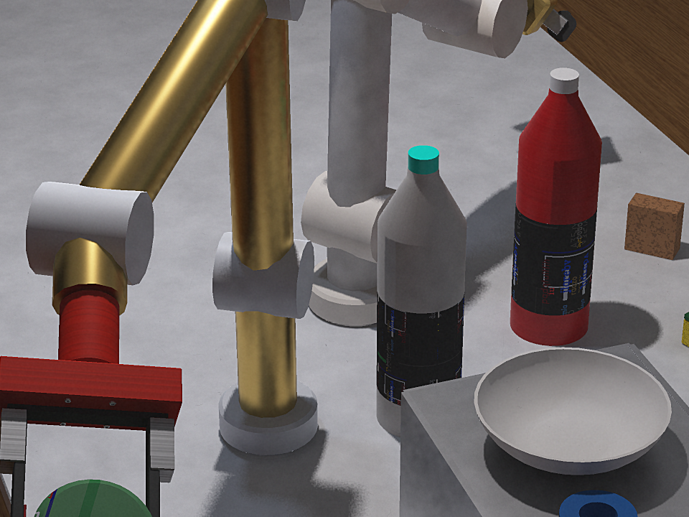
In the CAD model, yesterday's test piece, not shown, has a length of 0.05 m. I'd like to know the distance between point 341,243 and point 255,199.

0.31 m.

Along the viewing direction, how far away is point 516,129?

2.53 m.

